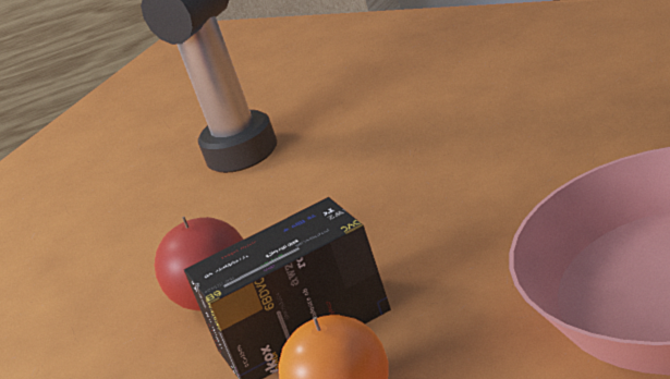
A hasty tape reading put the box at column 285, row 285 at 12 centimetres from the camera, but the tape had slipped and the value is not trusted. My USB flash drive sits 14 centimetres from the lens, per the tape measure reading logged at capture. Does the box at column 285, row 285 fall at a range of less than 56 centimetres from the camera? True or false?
False
